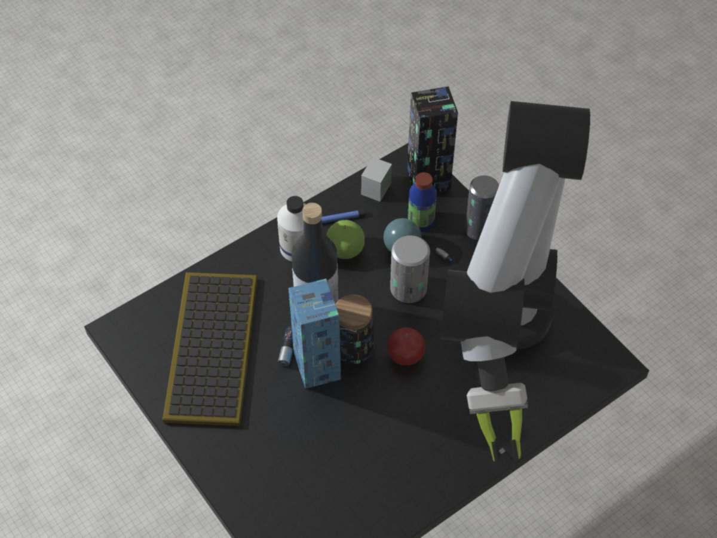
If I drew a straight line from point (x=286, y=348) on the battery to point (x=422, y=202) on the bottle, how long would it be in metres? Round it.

0.4

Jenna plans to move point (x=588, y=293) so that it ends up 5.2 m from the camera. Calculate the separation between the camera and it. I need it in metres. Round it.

3.2

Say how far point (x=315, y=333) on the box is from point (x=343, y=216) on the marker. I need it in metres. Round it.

0.4

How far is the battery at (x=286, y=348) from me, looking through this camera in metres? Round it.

2.1

